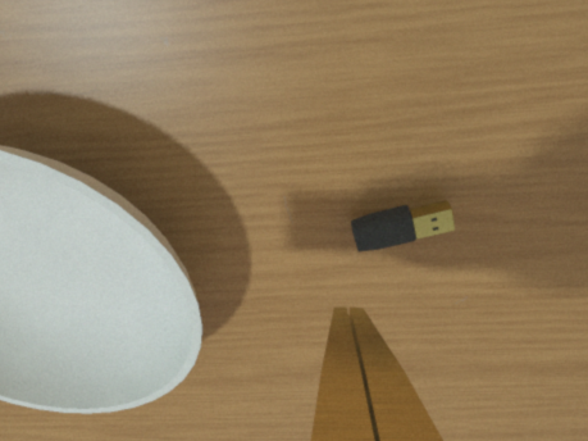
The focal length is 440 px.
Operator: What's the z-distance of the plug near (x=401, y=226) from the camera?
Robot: It's 134 millimetres away.
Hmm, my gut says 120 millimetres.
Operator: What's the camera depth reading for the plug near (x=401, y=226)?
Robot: Looks like 134 millimetres.
